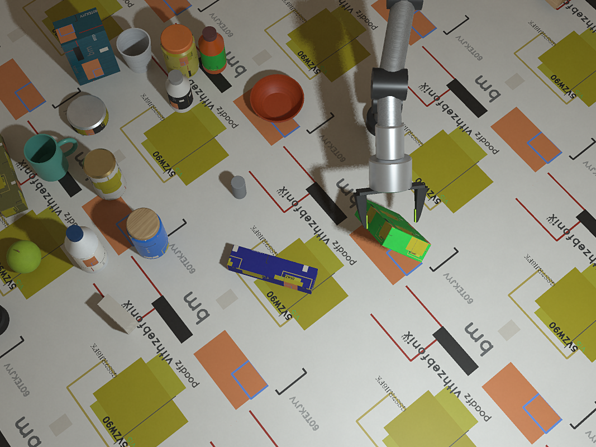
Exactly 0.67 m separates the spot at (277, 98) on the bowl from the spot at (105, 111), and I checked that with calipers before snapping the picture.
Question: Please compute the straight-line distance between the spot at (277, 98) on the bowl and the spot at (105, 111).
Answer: It comes to 0.67 m.

